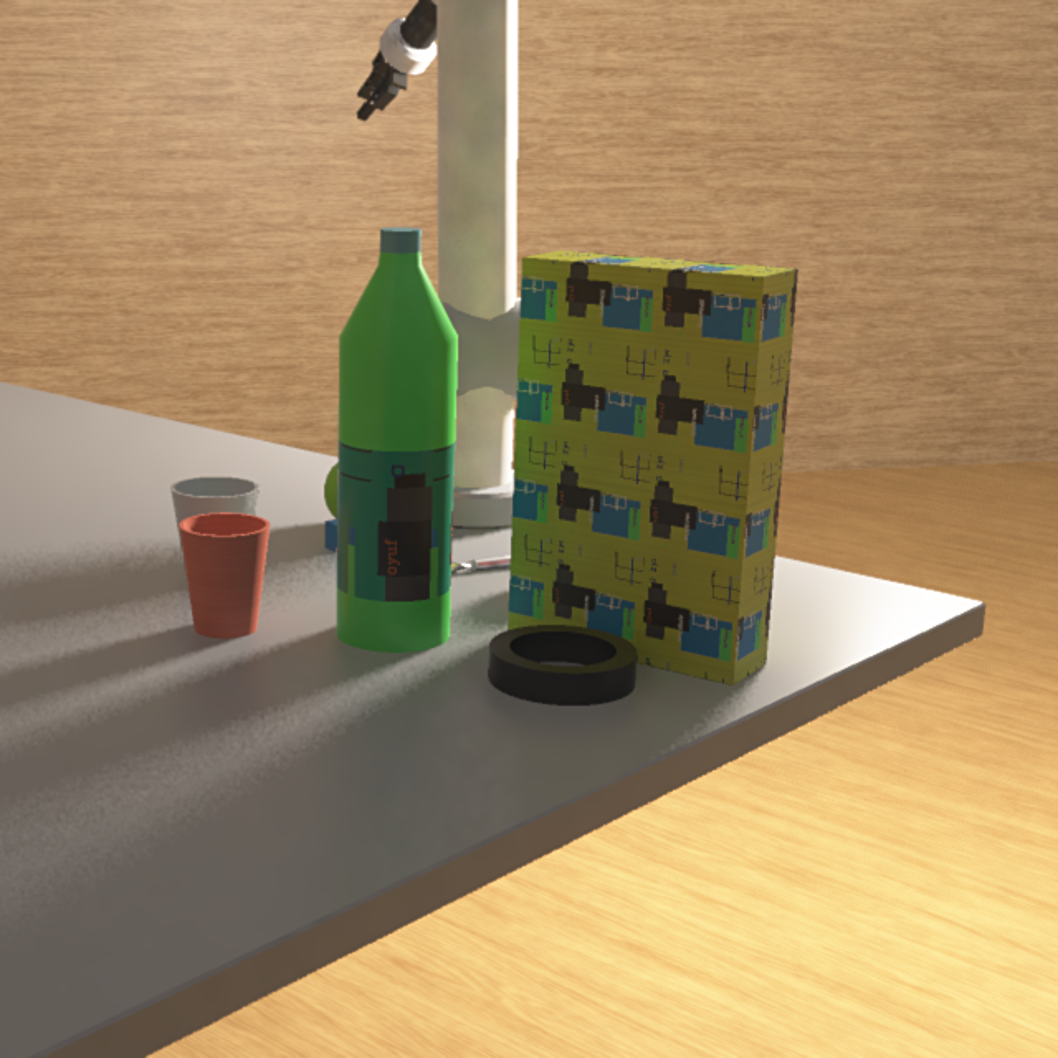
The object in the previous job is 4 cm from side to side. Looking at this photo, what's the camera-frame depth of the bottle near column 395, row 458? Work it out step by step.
Physical size: about 8.5 cm
Edges: (338, 439), (453, 441)
Size in pixels = sqrt((453 - 338)^2 + (441 - 439)^2) = 115 px
Focal length: about 1720 px
Depth = focal length * physical size / size in pixels = 1720 * 8.5 / 115 = 127.1 cm
